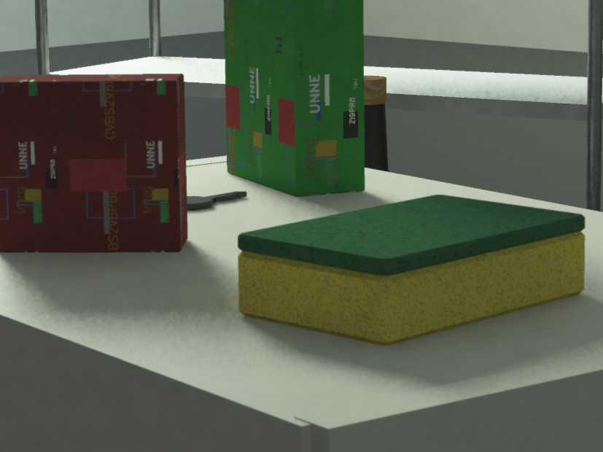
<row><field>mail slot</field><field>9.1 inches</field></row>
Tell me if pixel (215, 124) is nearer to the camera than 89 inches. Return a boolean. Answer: false
